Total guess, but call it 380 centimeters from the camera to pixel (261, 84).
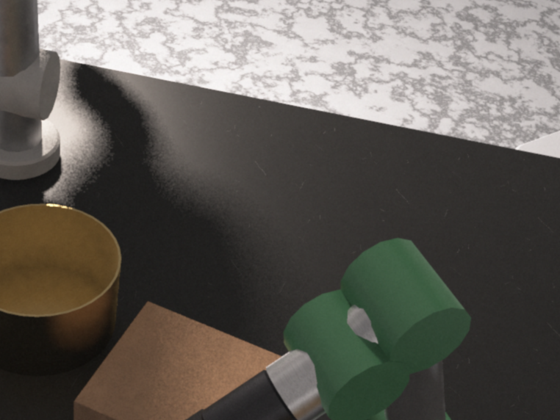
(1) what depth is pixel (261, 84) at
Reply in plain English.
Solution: About 287.7 centimeters from the camera.
